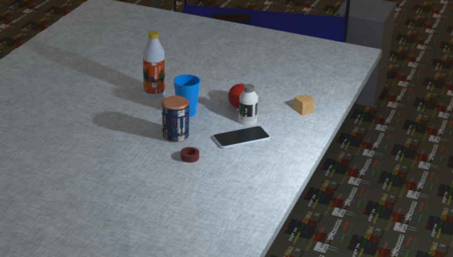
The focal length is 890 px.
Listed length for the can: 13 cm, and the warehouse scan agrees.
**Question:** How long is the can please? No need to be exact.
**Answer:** 13 cm

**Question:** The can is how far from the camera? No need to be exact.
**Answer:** 248 cm

